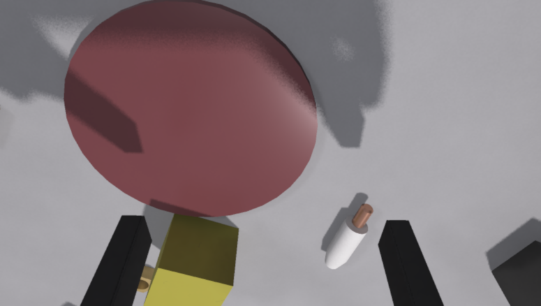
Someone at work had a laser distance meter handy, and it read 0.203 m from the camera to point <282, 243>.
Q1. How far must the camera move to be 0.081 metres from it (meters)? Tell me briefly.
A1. That comes to 0.122 metres.

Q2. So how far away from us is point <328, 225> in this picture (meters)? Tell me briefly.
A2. The depth is 0.194 metres.

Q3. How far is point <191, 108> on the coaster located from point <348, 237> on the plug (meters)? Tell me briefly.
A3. 0.1 metres

